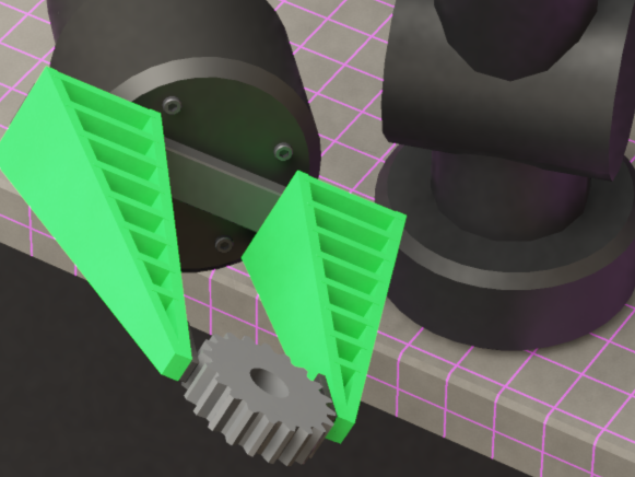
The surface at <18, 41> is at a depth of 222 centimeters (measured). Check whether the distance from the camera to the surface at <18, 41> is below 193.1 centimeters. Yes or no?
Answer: No.
